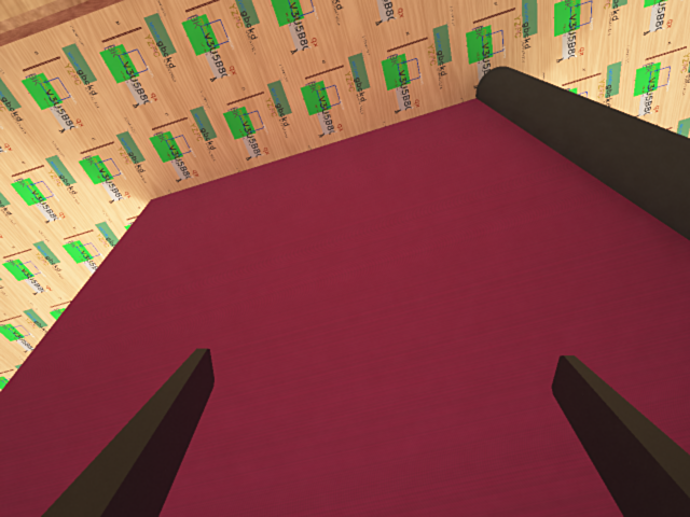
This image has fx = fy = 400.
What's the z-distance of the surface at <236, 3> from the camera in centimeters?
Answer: 69.5cm.
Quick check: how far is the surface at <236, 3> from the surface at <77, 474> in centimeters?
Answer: 72.4cm.
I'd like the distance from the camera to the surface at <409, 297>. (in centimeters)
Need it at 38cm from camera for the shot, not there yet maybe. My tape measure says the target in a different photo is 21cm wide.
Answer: 39.2cm.
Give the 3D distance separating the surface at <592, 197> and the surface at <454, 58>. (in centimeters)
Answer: 46.2cm.
